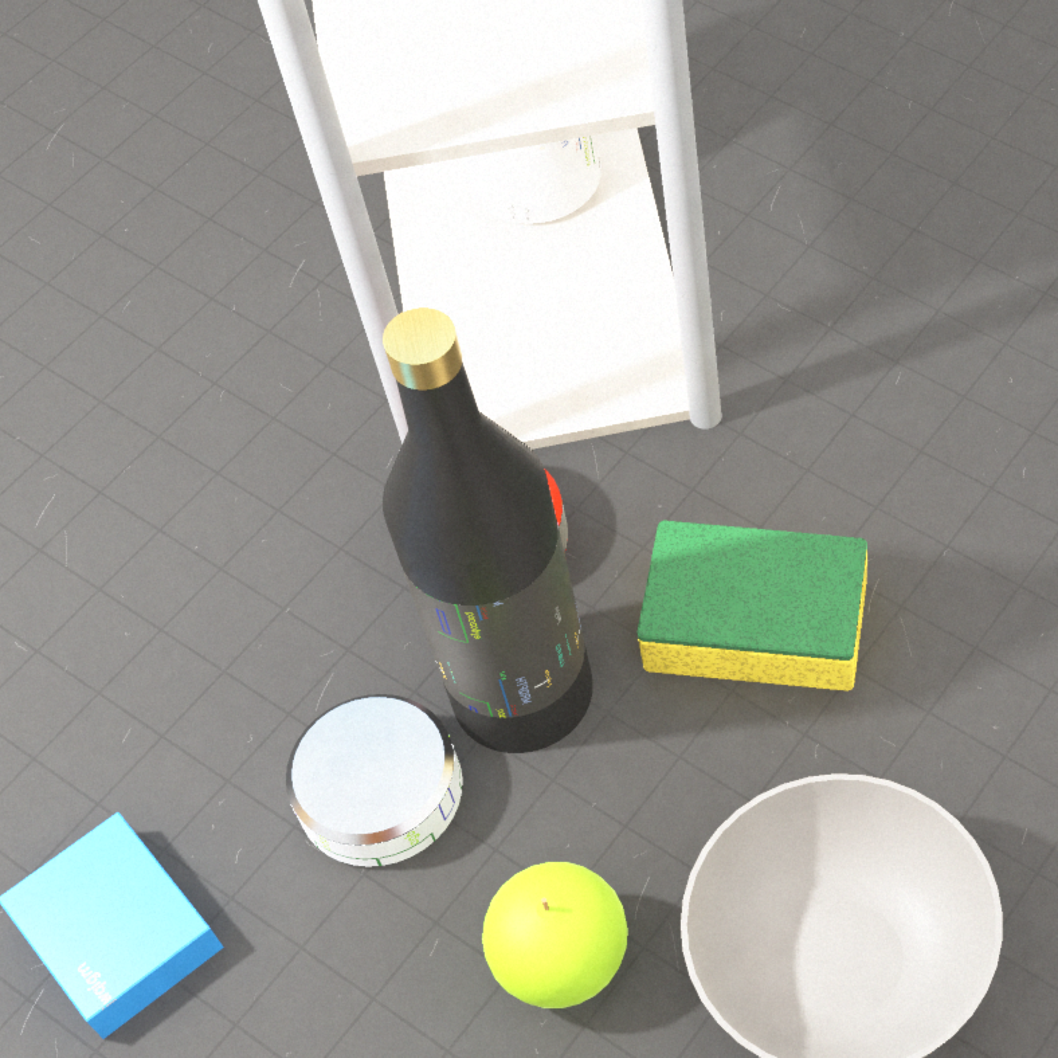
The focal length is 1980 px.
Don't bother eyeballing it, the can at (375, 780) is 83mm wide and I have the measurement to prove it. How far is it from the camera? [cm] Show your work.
Real size = 8.3 cm (from the question)
Edges: (299, 818), (450, 742)
Apparent size = sqrt((450 - 299)^2 + (818 - 742)^2) = 169 px
Depth = focal length * real size / apparent size = 1980 * 8.3 / 169 = 97.2 cm
